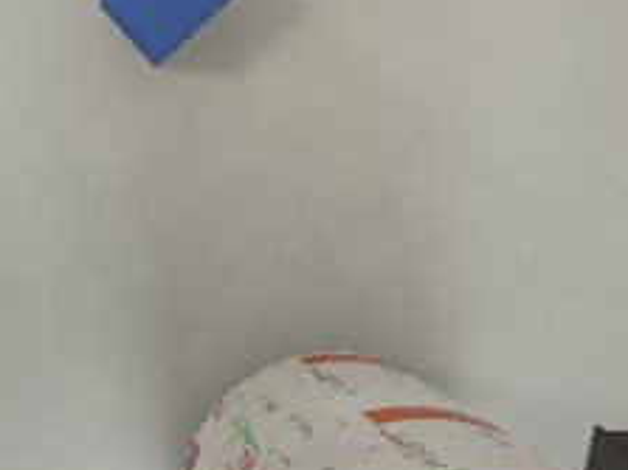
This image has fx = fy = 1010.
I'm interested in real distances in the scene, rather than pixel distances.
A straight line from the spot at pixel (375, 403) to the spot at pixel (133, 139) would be 0.082 metres long.
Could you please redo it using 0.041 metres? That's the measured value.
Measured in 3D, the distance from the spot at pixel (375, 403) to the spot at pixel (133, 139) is 0.041 metres.
